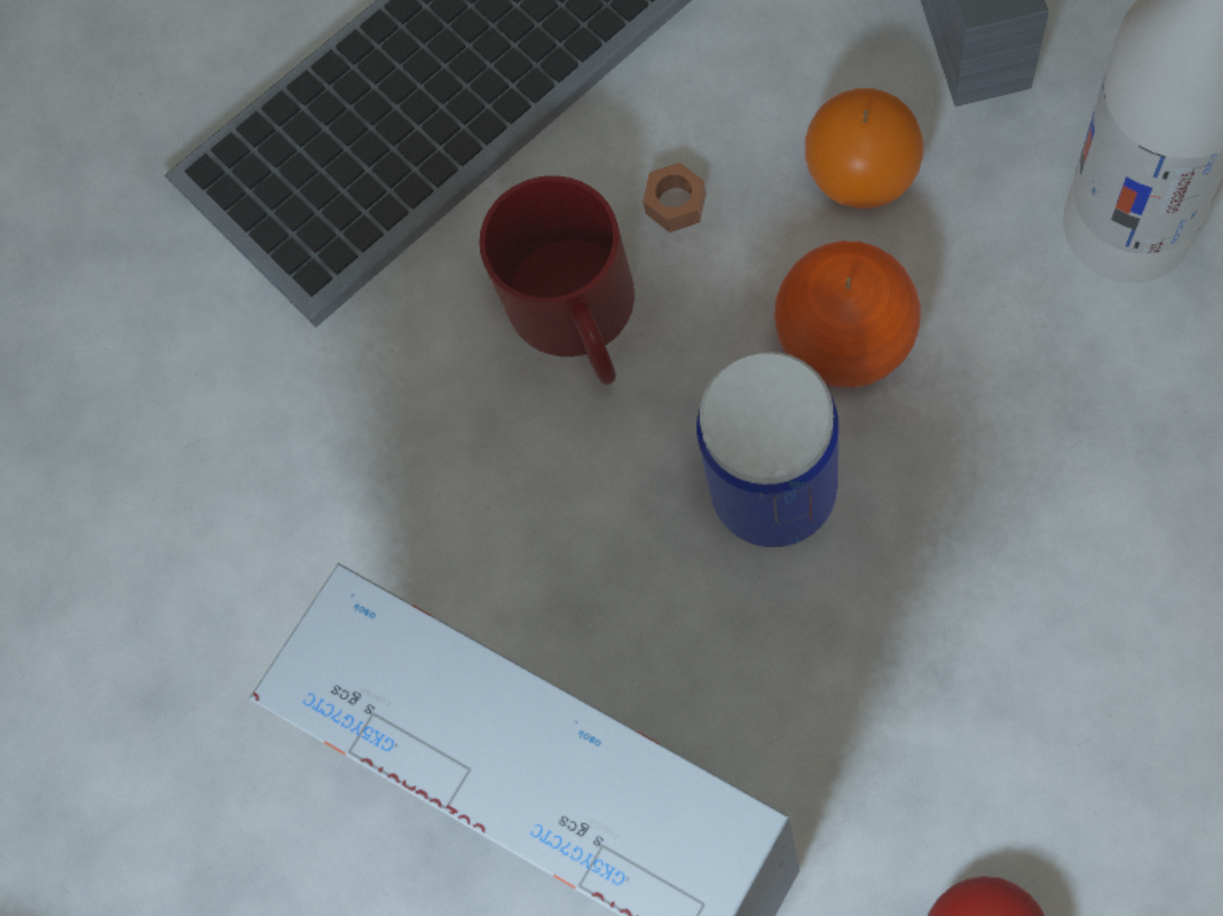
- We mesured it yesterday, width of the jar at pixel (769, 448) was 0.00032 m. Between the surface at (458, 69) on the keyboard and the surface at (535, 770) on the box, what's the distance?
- 0.524 m
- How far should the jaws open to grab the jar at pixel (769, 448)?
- It looks closer to 0.067 m, so I'd double-check that 0.00032 m.
